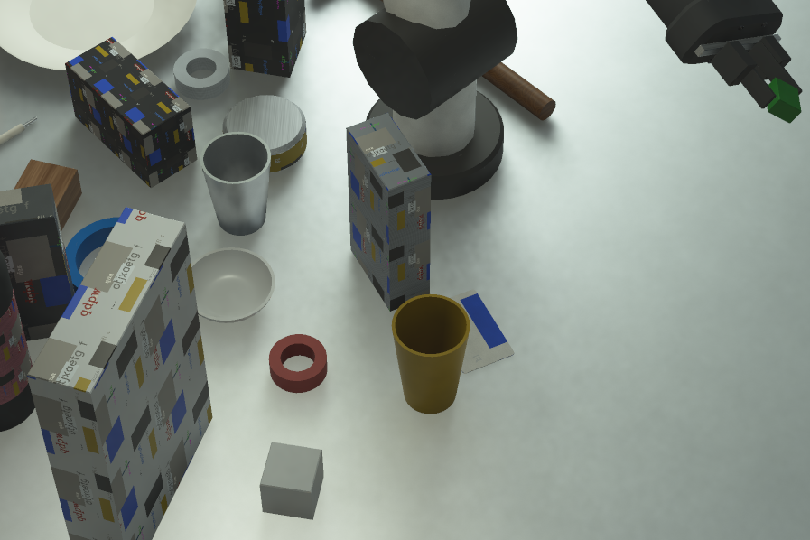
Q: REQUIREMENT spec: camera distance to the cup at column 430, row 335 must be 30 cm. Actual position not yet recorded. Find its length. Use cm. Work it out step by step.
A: Depth ≈ 170.1 cm
Opposite edges: (425, 294), (445, 409)
Apparent size = √((445 - 425)² + (409 - 294)²) = 117 px
Focal length ≈ 1890 px
Actual size = depth · apparent size / focal length = 170.1 · 117 / 1890 = 10.5 cm
